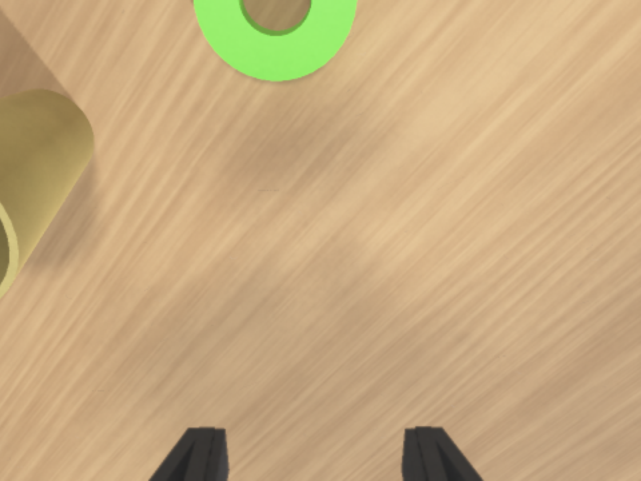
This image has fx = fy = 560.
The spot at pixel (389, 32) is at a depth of 270 mm.
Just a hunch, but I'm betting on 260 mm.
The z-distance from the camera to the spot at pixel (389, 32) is 270 mm.
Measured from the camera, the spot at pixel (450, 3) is 265 mm away.
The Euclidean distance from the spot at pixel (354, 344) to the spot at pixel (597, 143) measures 179 mm.
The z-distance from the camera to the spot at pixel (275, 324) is 348 mm.
